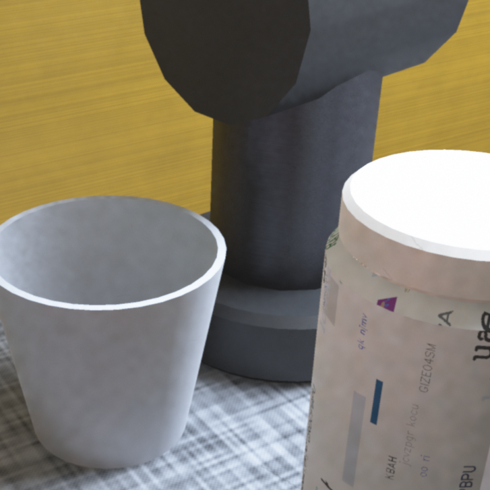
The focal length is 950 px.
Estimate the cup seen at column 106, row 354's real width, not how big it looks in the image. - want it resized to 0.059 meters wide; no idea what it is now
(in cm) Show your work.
Depth: about 35.4 cm
Edge pixels: (13, 358), (216, 296)
Size in pixels = sqrt((216 - 13)^2 + (358 - 296)^2) = 212 px
Actual size = depth * size in pixels / focal length = 35.4 * 212 / 950 = 7.9 cm
